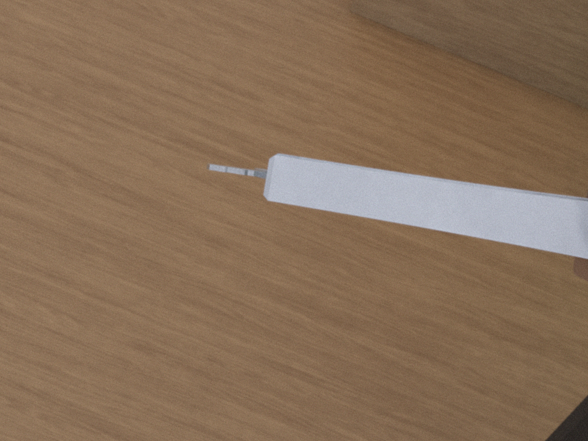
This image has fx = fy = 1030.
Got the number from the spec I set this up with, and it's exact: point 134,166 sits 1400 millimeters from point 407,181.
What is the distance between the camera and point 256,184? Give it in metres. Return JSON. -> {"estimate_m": 1.725}
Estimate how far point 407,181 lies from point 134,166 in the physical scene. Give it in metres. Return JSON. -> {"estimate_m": 1.4}
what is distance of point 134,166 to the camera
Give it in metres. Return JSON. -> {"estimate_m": 1.672}
